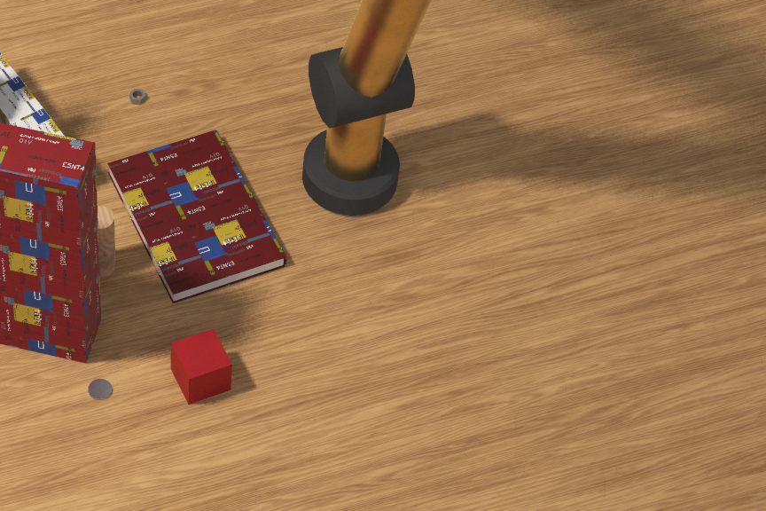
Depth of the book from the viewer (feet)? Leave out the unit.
6.9
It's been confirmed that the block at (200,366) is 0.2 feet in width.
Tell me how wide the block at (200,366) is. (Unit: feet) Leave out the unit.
0.2
